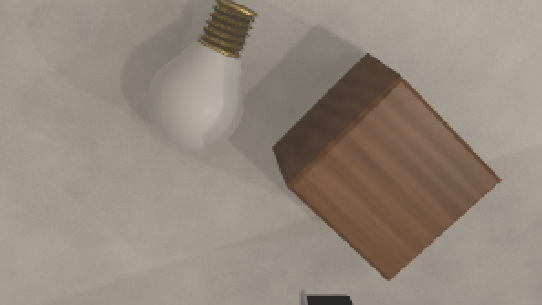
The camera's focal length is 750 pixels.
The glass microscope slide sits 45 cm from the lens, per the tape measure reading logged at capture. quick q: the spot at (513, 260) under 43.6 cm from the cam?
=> Yep.
